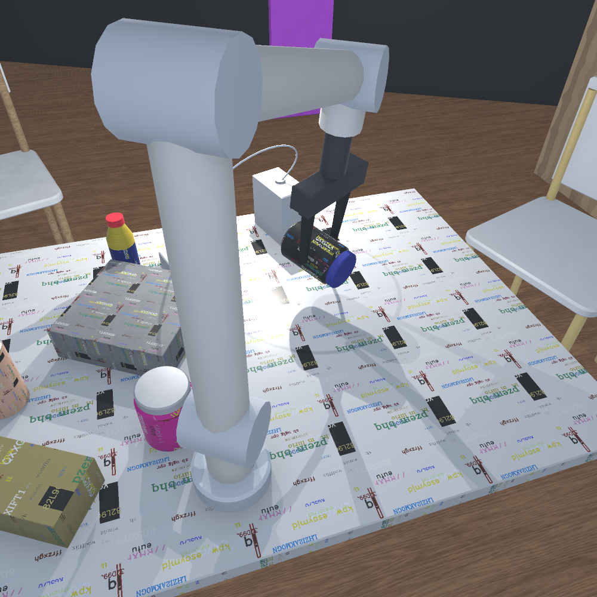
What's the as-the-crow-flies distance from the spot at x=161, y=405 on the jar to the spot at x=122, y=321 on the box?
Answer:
around 0.22 m
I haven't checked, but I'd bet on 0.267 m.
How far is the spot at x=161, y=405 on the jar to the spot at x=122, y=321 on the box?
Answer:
around 0.22 m
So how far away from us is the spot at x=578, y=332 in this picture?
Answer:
around 1.355 m
